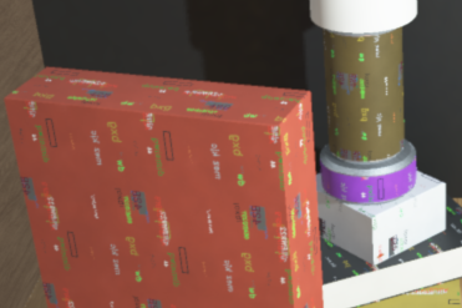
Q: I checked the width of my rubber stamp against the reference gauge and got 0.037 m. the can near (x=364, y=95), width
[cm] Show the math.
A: Distance ≈ 100.1 cm
Opposite edges: (327, 96), (403, 94)
Span in pixels = √((403 − 327)² + (96 − 94)²) = 76 px
Focal length ≈ 1190 px
True span = distance × span in pixels ÷ focal length = 100.1 × 76 ÷ 1190 = 6.4 cm
